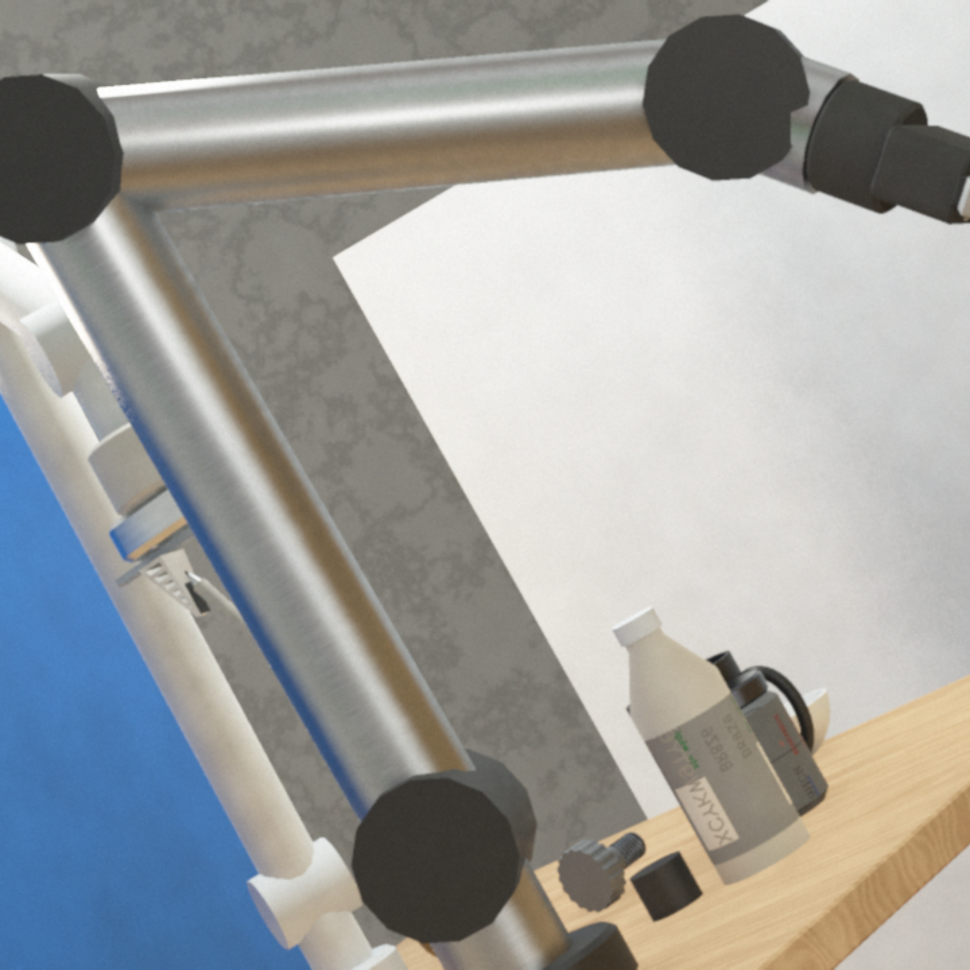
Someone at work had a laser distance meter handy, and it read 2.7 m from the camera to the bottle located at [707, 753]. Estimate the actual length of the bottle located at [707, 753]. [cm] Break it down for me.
Distance ~ 270.0 cm (given)
Opposite edges: (631, 617), (770, 865)
Apparent size = sqrt((770 - 631)**2 + (865 - 617)**2) = 284 px
Focal length ~ 4230 px
Physical size = distance * apparent size / focal length = 270.0 * 284 / 4230 = 18.1 cm
